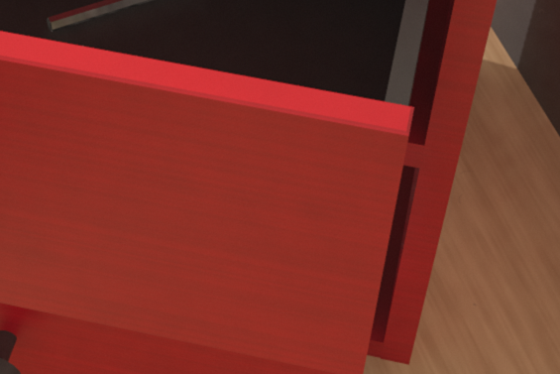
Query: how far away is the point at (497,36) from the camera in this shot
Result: 90 centimetres
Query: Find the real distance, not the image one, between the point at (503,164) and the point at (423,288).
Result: 18 centimetres
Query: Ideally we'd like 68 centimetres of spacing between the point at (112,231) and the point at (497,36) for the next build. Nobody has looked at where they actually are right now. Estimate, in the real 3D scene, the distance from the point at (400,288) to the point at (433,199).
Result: 8 centimetres
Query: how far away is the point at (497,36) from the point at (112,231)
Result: 48 centimetres
